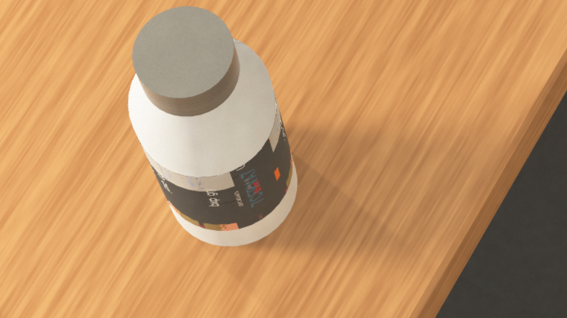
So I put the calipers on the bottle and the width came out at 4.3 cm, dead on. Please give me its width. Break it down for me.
Physical size = 4.3 cm (given)
There's nothing to calculate: the width is 4.3 cm.
